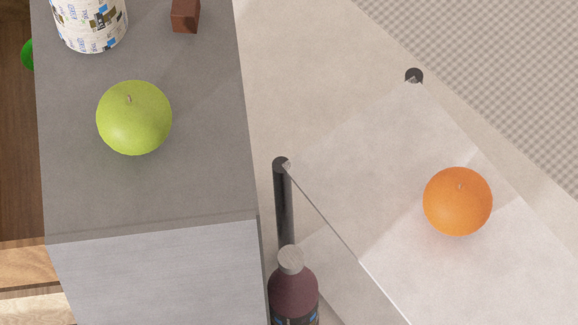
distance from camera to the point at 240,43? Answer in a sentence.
It's roughly 7.3ft from the lens.
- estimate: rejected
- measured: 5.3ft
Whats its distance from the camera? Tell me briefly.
Depth: 5.3ft.
